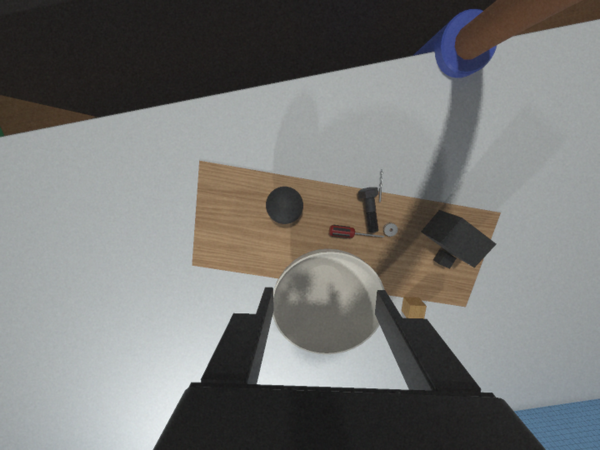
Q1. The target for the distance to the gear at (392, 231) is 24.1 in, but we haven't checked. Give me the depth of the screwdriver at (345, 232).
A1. 18.3 in.

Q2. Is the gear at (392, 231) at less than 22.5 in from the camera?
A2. Yes.

